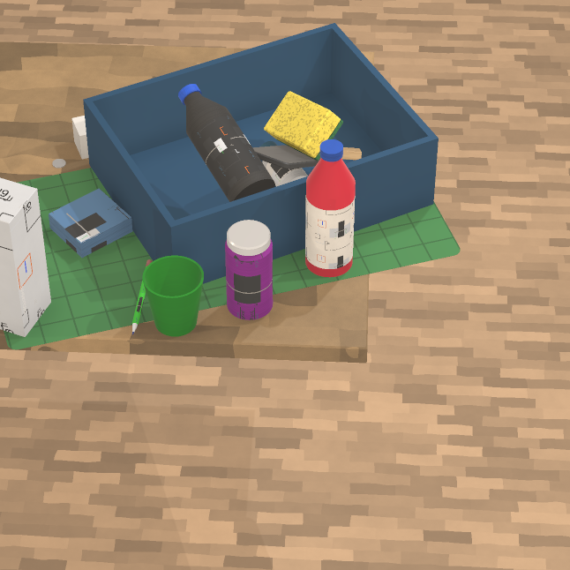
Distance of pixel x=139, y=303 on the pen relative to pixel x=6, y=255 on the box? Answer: 0.21 meters
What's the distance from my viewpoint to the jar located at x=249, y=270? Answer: 2.32 meters
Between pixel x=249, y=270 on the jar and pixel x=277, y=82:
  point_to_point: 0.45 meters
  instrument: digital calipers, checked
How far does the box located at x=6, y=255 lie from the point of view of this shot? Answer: 2.25 meters
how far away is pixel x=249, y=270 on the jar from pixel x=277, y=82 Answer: 0.45 meters
